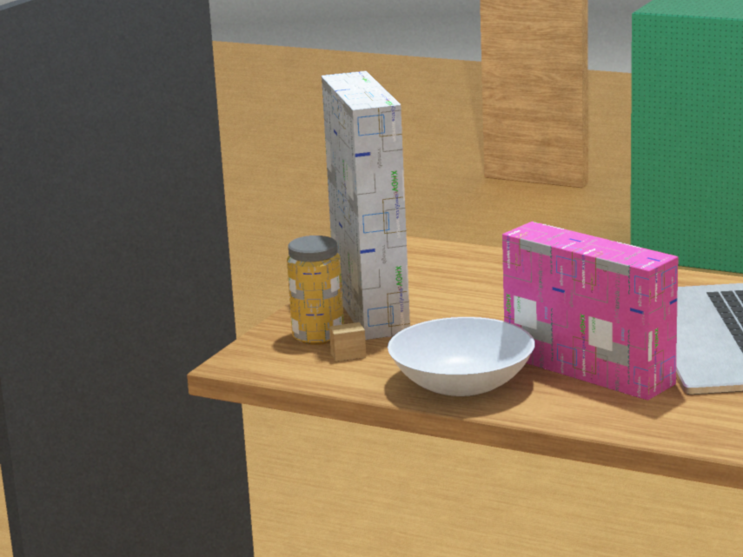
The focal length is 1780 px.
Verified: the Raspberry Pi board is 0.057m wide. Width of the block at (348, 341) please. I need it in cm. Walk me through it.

Depth ≈ 221.6 cm
Edges: (330, 344), (364, 339)
Span in pixels = √((364 - 330)² + (344 - 339)²) = 34 px
Real span = depth × span in pixels / focal length = 221.6 × 34 / 1780 = 4.2 cm
